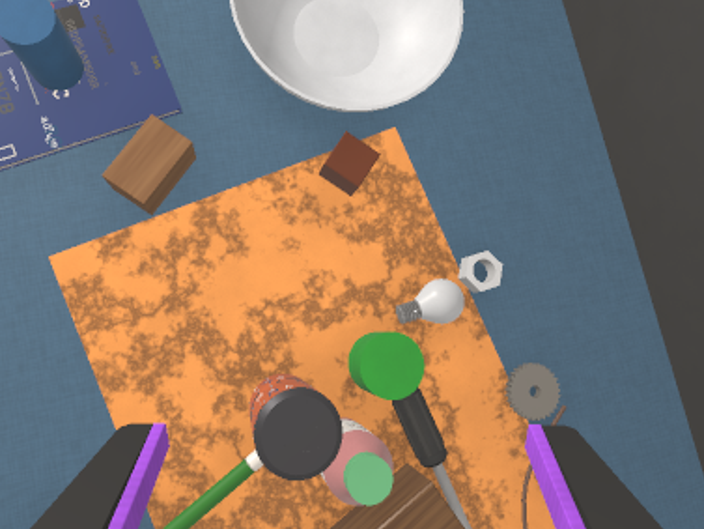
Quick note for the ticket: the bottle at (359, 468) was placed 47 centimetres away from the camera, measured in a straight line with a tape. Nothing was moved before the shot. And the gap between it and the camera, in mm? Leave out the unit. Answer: 470
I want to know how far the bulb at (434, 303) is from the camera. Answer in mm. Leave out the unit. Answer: 596
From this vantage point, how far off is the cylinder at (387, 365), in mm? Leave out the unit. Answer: 560
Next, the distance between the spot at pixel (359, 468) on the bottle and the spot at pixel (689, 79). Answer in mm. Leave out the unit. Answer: 767
